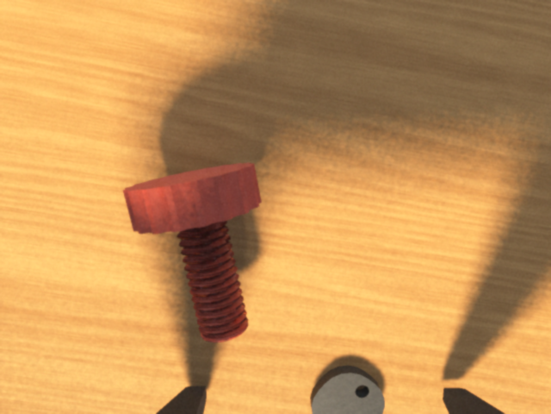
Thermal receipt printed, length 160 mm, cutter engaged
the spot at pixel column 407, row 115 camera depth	102 mm
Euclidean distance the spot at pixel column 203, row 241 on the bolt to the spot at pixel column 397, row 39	68 mm
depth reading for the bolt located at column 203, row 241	87 mm
